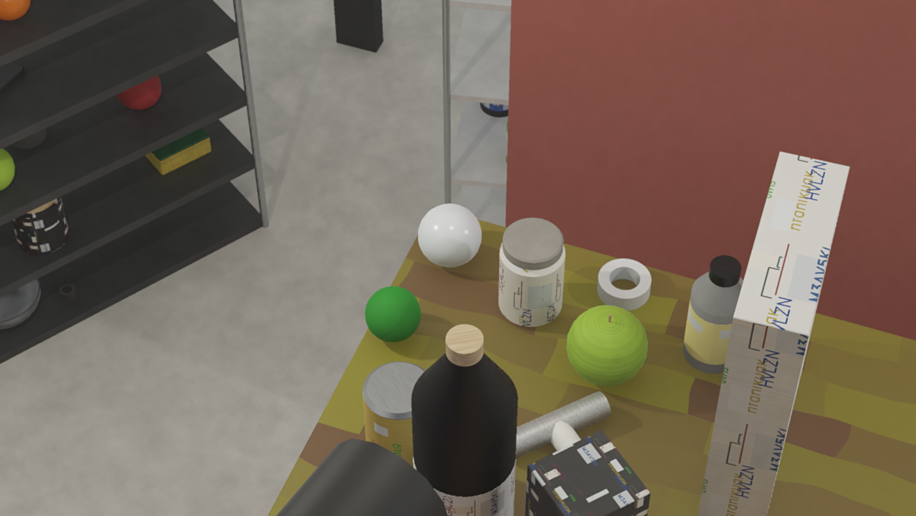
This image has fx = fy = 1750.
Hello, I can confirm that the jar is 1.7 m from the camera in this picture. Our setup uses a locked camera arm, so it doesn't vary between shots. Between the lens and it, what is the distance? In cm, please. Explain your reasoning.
Distance from the camera ≈ 170.0 cm (as stated)
No estimate is needed, so the answer is 170.0 cm.
